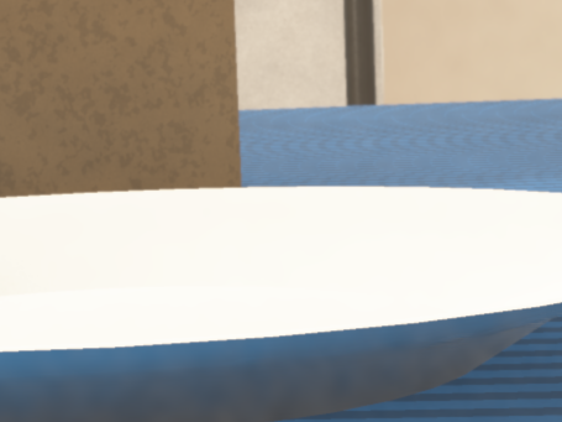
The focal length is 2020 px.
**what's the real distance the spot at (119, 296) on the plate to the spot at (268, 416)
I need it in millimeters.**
108 millimetres.

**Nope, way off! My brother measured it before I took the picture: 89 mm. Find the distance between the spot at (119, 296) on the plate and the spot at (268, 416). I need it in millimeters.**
89 millimetres.

